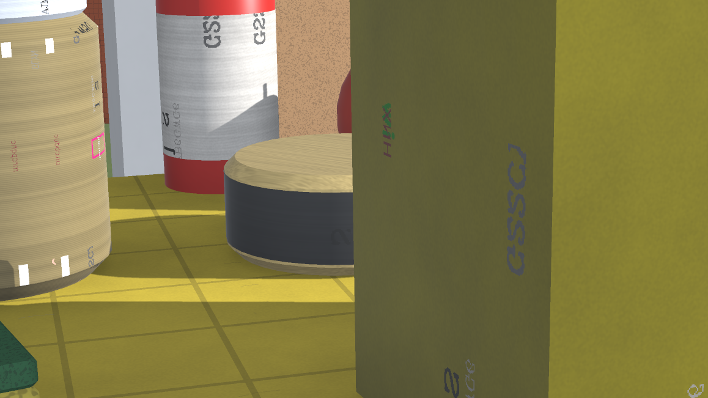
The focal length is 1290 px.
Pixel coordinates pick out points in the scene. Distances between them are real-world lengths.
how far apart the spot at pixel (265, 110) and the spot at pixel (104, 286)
about 15.6 centimeters

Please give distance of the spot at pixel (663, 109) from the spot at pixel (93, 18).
about 423.1 centimeters

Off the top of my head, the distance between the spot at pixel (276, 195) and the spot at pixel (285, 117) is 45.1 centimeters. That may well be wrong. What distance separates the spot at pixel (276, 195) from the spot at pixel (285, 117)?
about 138.9 centimeters

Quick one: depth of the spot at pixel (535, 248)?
about 24.2 centimeters

